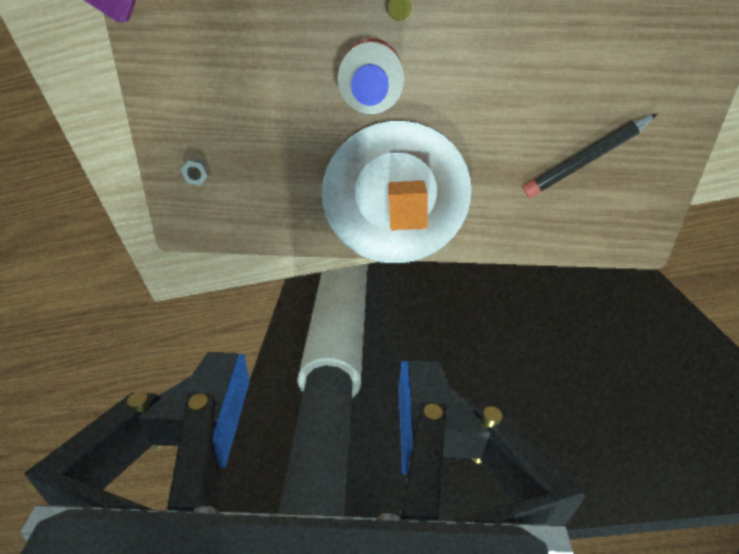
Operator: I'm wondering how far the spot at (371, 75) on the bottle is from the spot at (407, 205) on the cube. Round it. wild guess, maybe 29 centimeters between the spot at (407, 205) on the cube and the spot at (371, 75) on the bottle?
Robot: Straight line: 16 centimeters.
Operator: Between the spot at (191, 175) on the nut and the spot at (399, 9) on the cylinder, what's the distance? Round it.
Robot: Around 28 centimeters.
